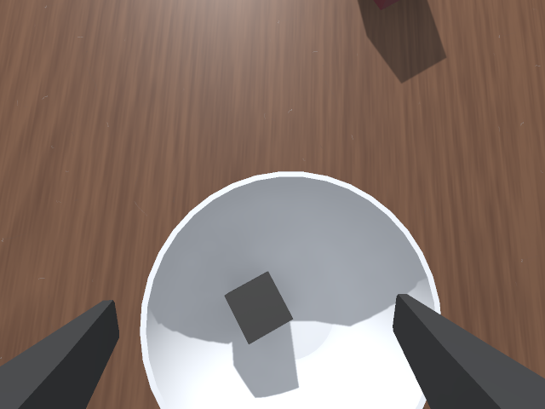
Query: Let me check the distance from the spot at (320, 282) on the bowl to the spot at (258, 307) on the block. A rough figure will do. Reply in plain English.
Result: ~5 cm
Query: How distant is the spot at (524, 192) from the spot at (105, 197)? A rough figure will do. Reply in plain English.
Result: Just about 30 cm.
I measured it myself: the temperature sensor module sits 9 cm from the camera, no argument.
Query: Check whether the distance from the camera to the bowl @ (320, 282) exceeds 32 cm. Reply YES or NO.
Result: NO
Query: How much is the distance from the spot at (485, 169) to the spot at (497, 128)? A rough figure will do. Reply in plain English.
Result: ~3 cm
